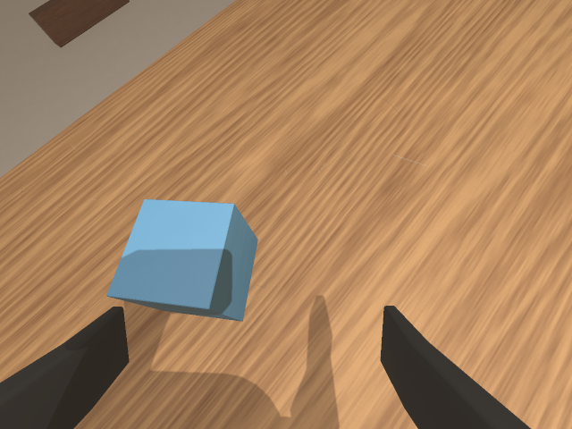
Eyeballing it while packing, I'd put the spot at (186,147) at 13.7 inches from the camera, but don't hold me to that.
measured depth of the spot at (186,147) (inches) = 9.2
